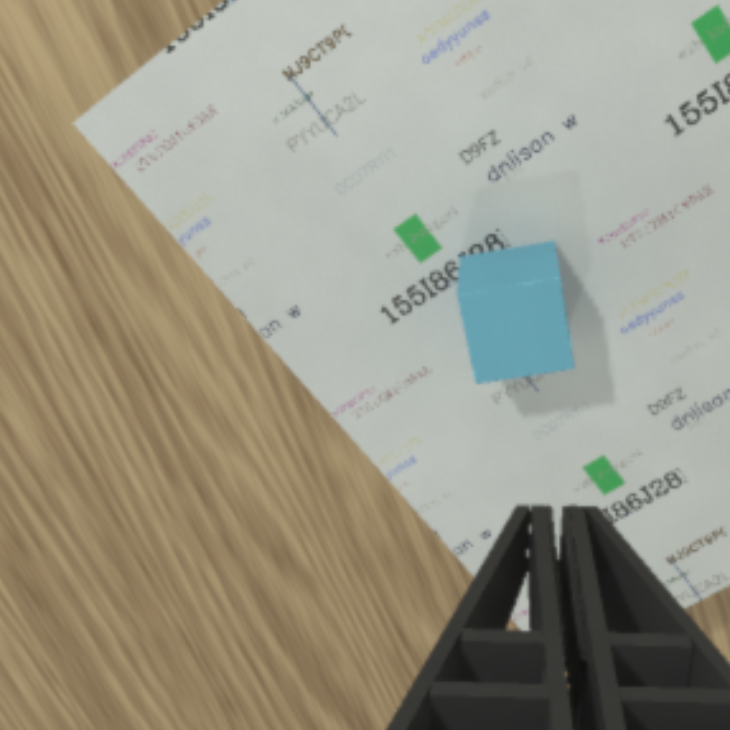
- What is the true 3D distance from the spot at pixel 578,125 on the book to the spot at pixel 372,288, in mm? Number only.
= 68
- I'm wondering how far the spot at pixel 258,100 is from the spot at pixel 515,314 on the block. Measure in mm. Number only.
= 81
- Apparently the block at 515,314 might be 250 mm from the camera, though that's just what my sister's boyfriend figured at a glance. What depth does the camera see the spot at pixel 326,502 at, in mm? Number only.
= 359
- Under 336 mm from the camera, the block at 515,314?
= yes
